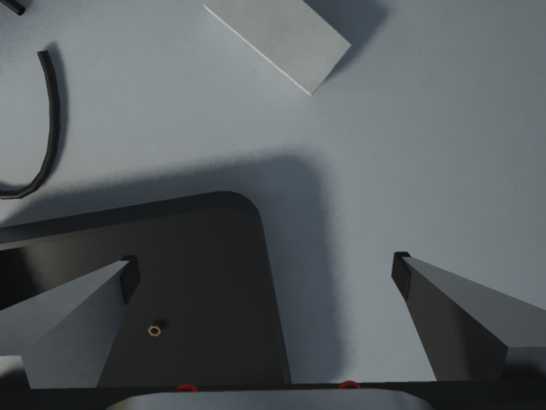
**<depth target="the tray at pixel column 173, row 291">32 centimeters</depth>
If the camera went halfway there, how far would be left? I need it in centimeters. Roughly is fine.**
That comes to 16 centimeters.

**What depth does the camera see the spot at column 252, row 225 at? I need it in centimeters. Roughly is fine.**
27 centimeters.

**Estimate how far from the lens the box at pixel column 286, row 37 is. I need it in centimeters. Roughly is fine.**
The camera is 24 centimeters from the box at pixel column 286, row 37.

